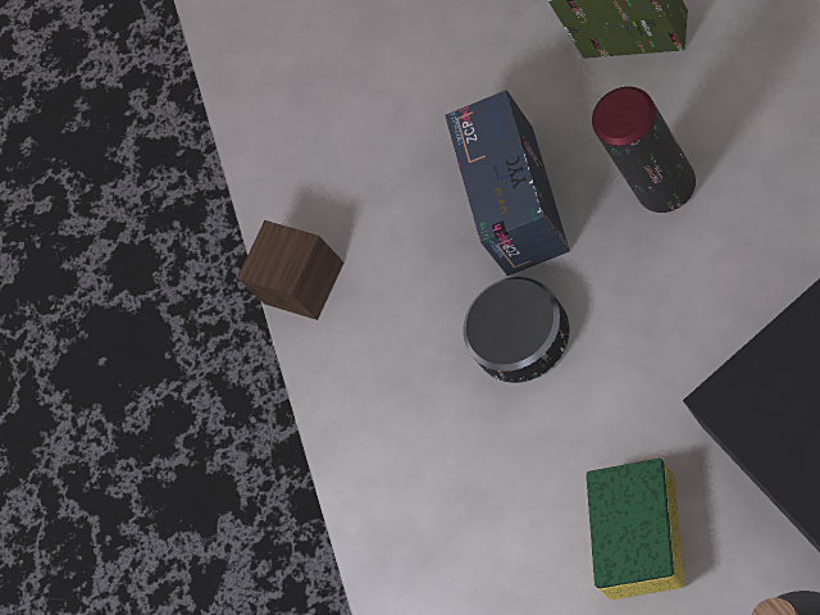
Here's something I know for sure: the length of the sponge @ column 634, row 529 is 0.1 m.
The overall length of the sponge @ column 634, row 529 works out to 0.1 m.
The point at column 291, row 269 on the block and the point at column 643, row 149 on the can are 0.32 m apart.
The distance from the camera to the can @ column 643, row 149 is 1.92 m.
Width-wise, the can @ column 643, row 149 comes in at 0.05 m.
